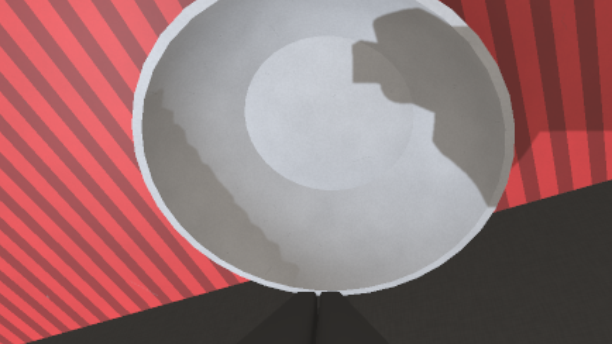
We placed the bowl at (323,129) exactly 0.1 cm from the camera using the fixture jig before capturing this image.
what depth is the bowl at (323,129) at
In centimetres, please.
That 0.1 cm doesn't fit this picture. I'd estimate 18.8 cm.
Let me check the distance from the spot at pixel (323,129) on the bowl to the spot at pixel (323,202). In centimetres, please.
3.5 cm
